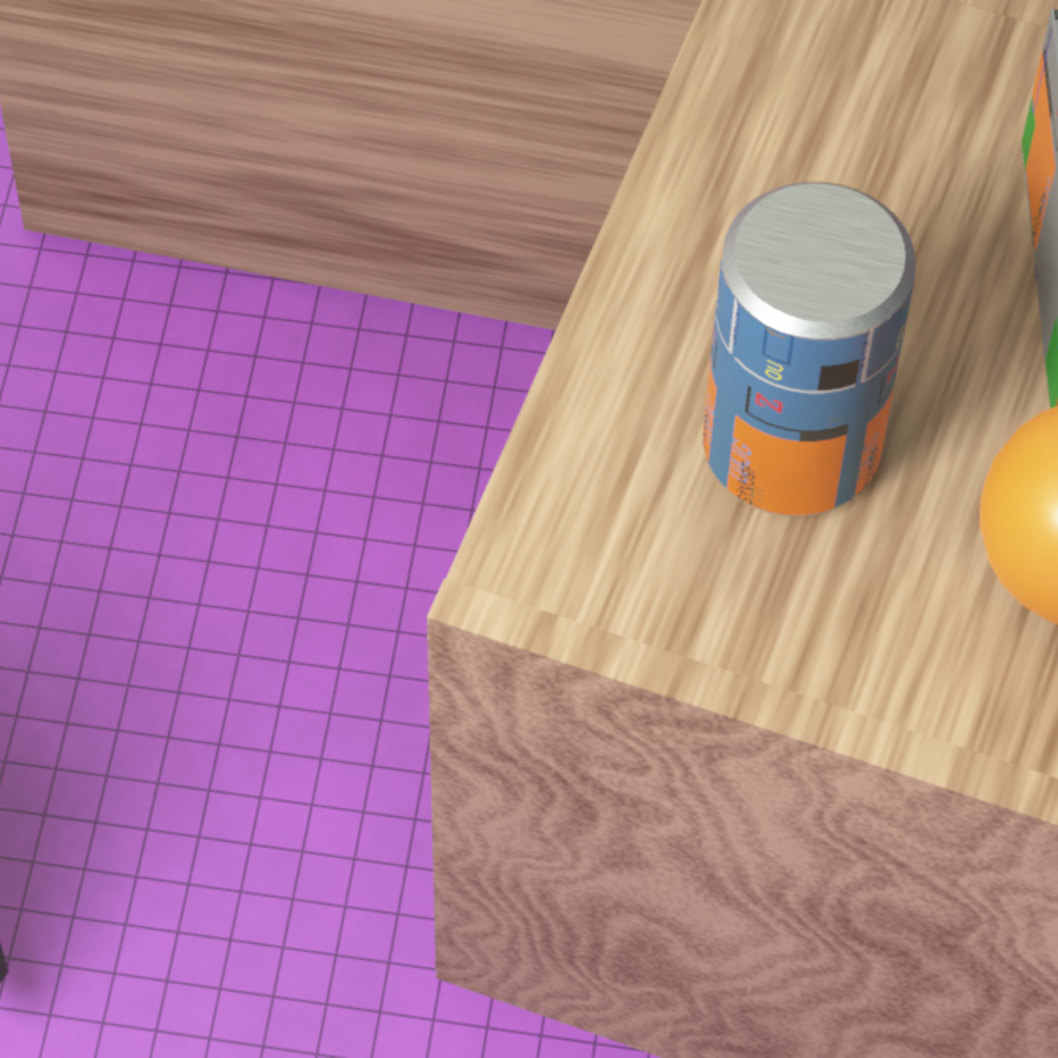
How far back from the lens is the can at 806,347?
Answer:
113.7 centimeters
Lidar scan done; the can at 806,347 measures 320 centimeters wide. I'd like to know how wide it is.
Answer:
About 6.4 centimeters, going by the photo. Is 320 centimeters a typo?
